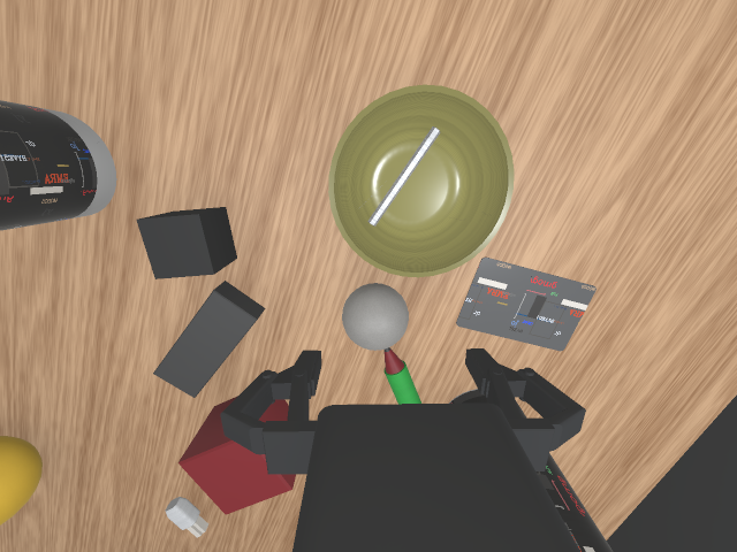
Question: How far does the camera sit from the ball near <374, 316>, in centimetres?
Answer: Around 18.2 centimeters.

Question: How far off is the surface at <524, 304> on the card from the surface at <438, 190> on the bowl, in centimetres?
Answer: Estimated: 10.4 centimeters.

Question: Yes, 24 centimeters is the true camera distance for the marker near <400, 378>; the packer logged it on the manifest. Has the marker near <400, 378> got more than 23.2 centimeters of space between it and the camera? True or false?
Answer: True.

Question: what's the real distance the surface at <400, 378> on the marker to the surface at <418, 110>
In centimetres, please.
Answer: 18.3 centimeters

